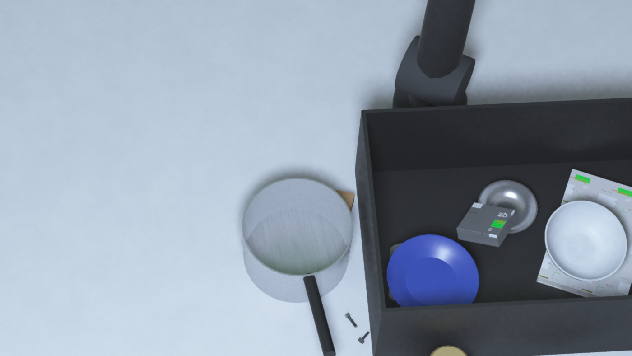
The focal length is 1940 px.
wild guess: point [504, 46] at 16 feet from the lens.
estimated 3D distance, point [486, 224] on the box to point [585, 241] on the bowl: 0.6 feet
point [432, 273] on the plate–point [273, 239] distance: 1 foot
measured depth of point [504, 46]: 12.5 feet
